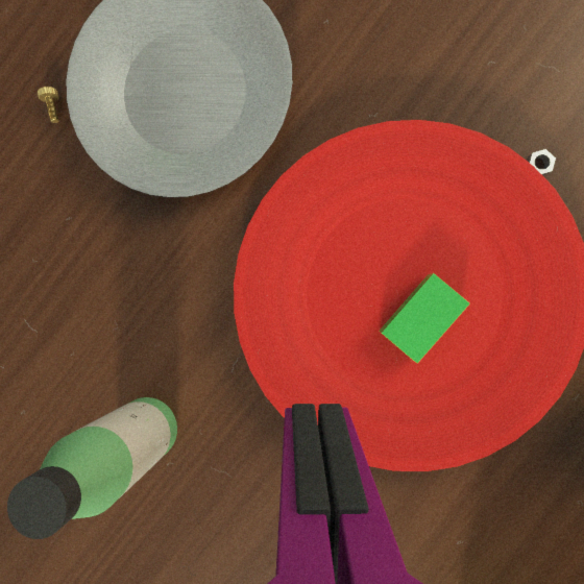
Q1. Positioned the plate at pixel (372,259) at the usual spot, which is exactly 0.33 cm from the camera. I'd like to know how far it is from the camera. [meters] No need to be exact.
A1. That 0.33 cm doesn't fit this picture. I'd estimate 0.33 m.

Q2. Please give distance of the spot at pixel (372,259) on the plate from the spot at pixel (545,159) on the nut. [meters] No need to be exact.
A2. About 0.14 m.

